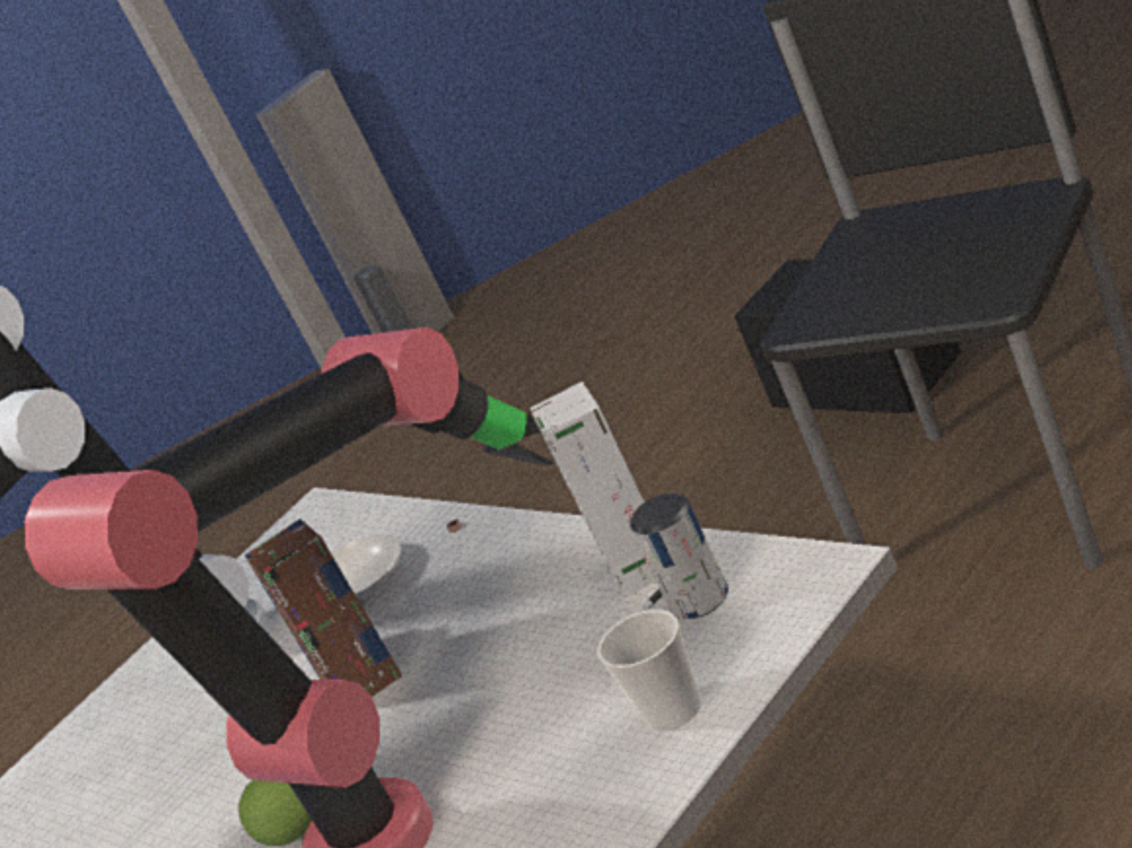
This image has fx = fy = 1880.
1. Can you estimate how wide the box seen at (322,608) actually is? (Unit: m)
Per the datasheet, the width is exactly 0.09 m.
0.09 m
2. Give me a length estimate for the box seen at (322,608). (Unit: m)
0.25 m
